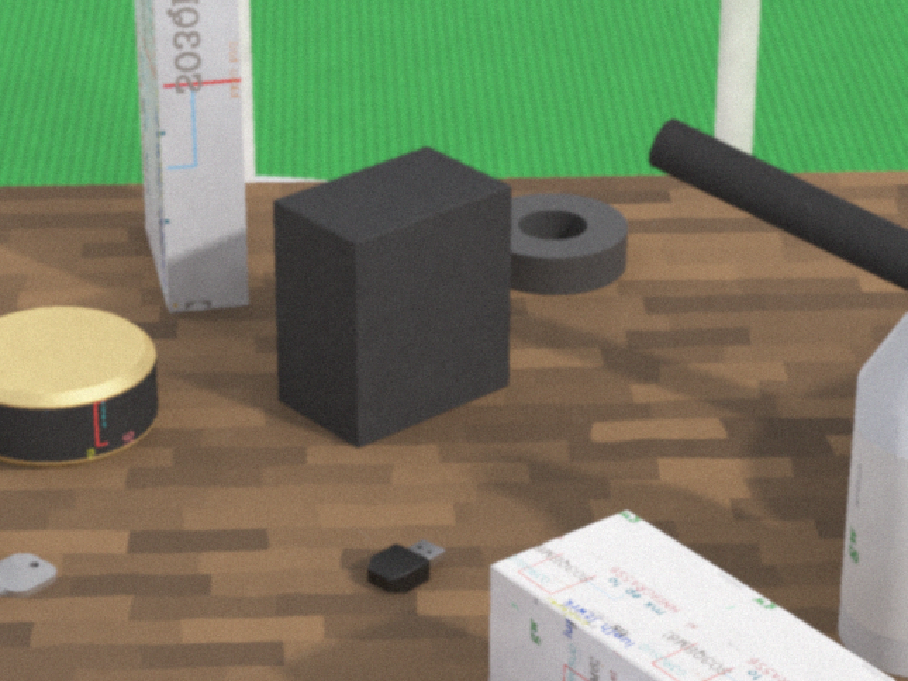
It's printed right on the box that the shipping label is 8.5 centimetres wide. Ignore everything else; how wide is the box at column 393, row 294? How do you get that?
Depth ~ 127.5 cm
Opposite edges: (276, 300), (510, 294)
Apparent size = sqrt((510 - 276)**2 + (300 - 294)**2) = 234 px
Focal length ~ 3040 px
Physical size = depth * apparent size / focal length = 127.5 * 234 / 3040 = 9.8 cm
